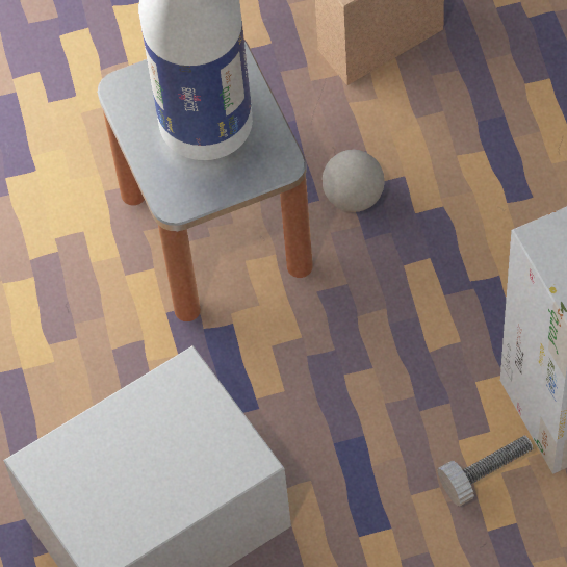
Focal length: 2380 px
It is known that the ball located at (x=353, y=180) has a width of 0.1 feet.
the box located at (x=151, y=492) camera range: 3.5 feet
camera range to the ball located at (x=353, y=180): 3.9 feet
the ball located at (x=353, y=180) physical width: 0.1 feet
